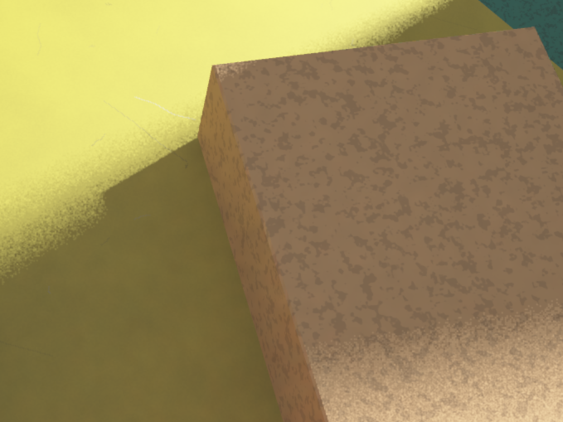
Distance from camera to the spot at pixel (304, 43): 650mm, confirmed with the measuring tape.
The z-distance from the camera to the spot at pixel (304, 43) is 650mm.
